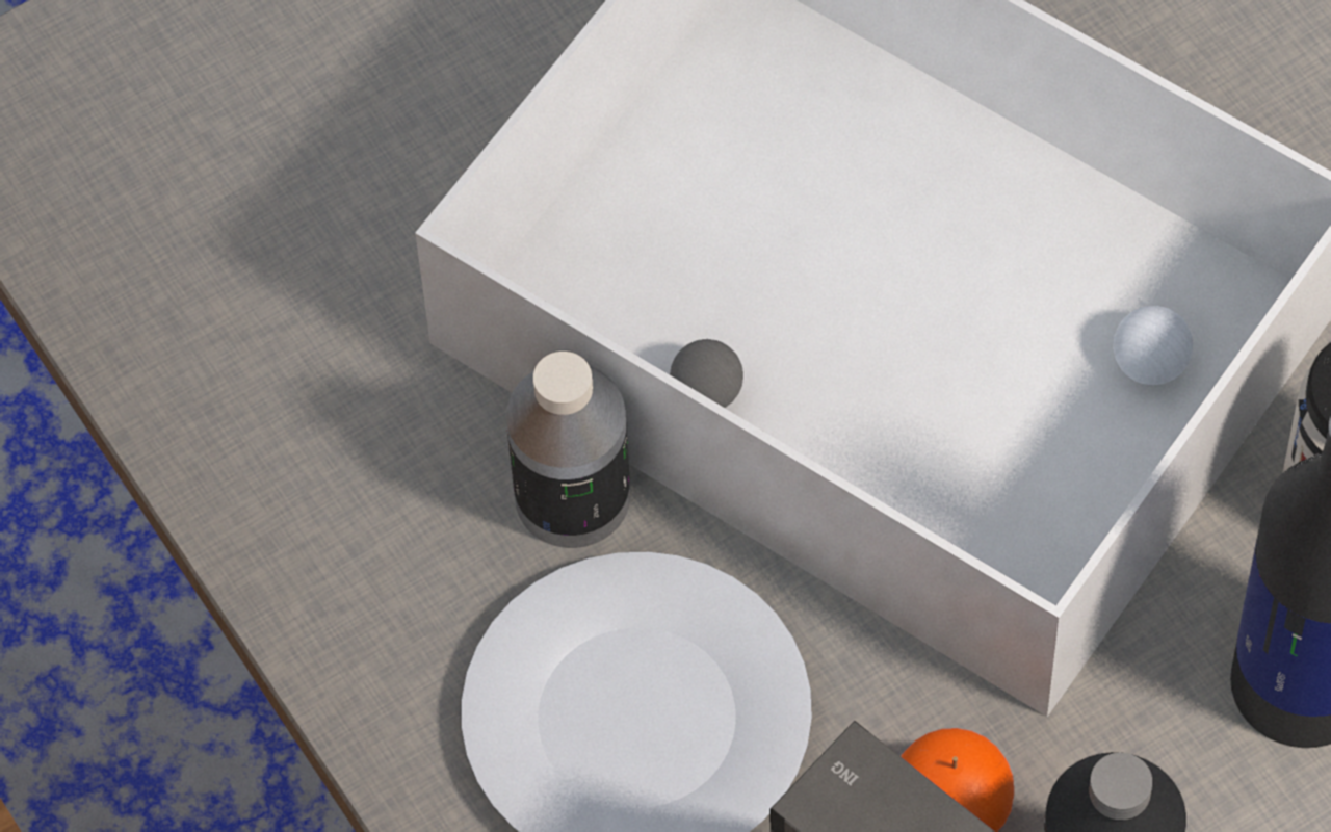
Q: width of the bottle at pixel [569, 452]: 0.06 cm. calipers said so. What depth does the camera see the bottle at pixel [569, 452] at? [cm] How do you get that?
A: 0.06 cm can't be right, so I'll go by the picture.
Physical size ≈ 6.1 cm
Opposite edges: (510, 454), (627, 445)
Size in pixels = √((627 − 510)² + (454 − 445)²) = 117 px
Focal length ≈ 4760 px
Distance from the camera = focal length × physical size / size in pixels = 4760 × 6.1 / 117 = 248.2 cm
